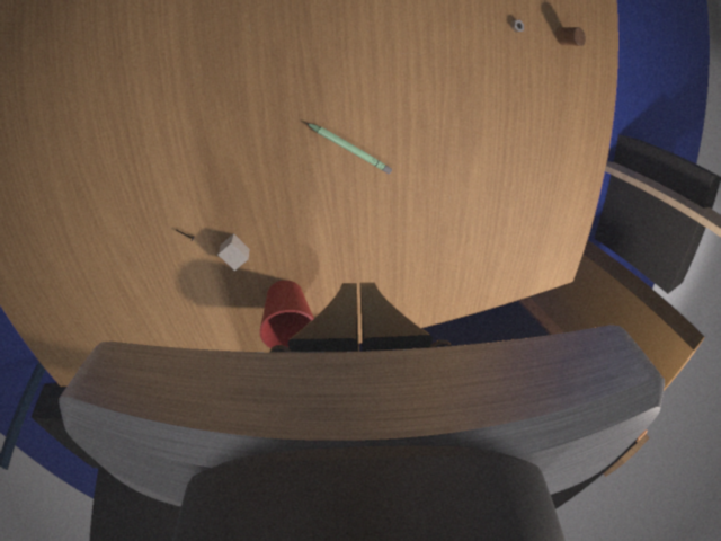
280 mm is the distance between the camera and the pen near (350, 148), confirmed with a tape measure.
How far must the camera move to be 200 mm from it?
80 mm

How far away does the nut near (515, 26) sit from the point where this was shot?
235 mm

